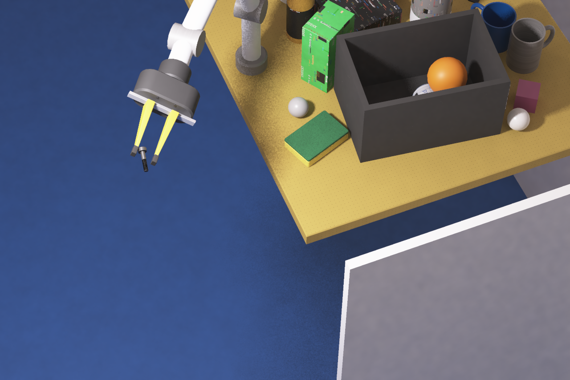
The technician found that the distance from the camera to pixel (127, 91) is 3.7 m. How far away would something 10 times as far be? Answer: 37 m
